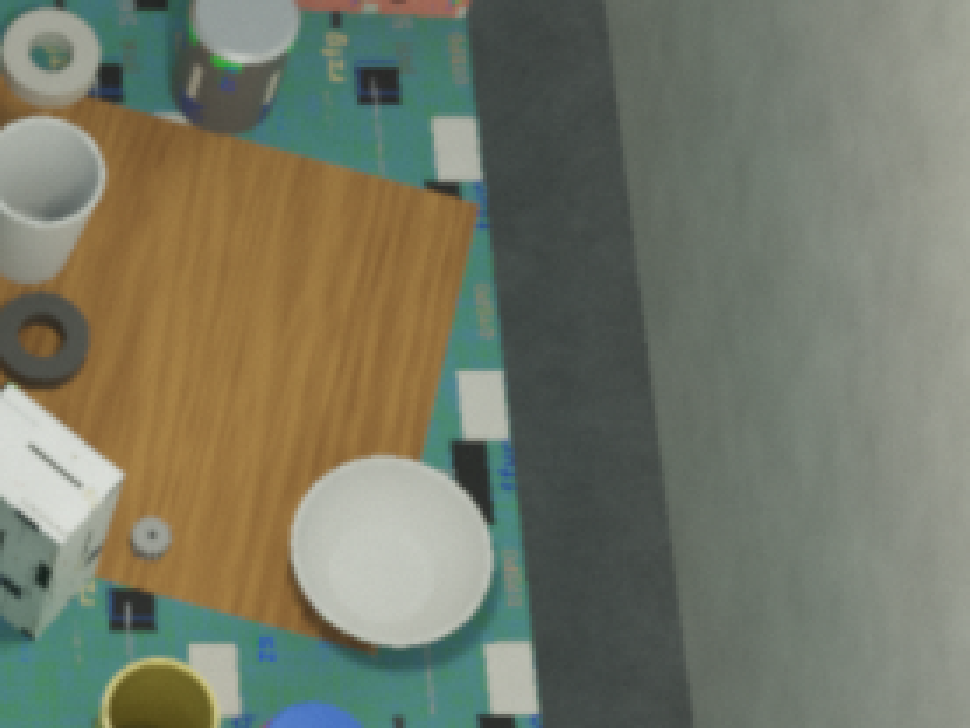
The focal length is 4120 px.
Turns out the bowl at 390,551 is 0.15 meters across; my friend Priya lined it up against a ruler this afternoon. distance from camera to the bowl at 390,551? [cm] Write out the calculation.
True size = 15.0 cm (as stated)
Edge pixels: (292, 553), (488, 553)
Size in pixels = 488 - 292 = 196 px
Depth = focal length × true size / size in pixels = 4120 × 15.0 / 196 = 315.3 cm
